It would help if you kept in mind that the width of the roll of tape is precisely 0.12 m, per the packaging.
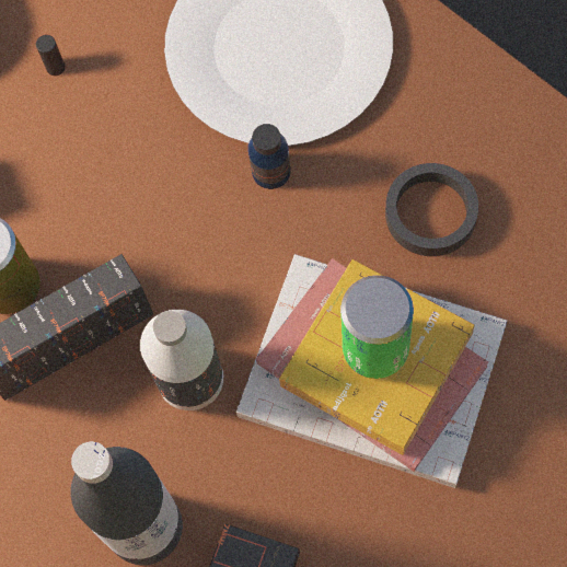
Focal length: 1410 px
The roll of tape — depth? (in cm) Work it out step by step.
Real span ≈ 12.0 cm (given)
Edges: (385, 209), (477, 209)
Span in the image = 477 - 385 = 92 px
Depth = focal length * real span / span in the image = 1410 * 12.0 / 92 = 183.9 cm
